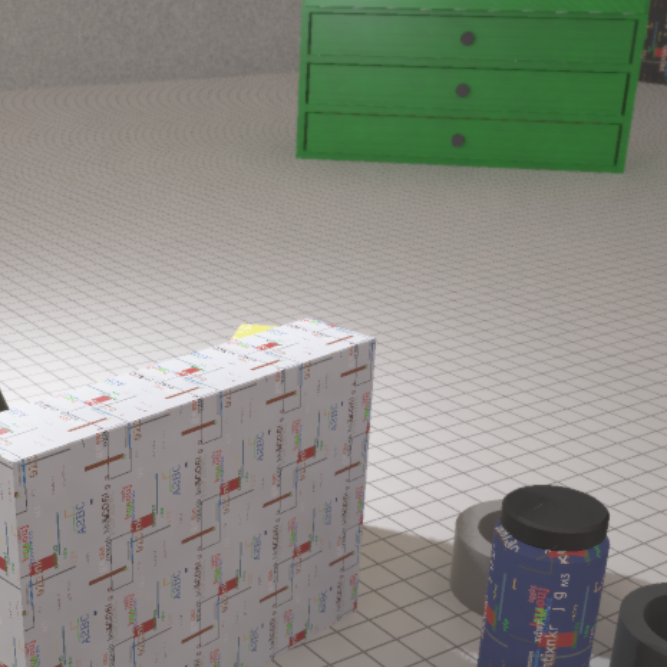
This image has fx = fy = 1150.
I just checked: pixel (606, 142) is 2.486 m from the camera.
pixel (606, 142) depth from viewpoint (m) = 2.486
